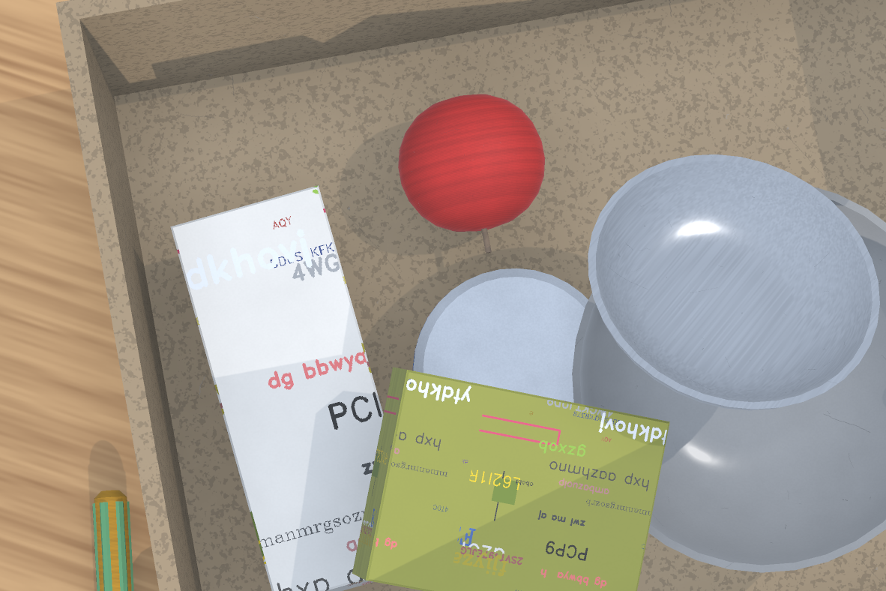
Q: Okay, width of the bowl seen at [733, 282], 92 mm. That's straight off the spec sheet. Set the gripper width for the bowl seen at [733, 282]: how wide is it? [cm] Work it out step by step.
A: Physical size ≈ 9.2 cm, as given
There's nothing to calculate: the width is 9.2 cm.
